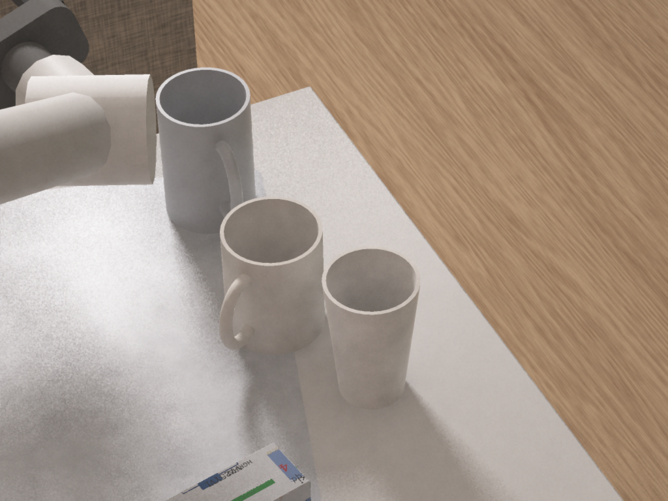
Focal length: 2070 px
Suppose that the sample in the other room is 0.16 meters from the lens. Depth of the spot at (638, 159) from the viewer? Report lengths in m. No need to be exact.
Looks like 2.7 meters.
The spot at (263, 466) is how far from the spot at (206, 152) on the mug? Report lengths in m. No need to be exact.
It's about 0.3 meters.
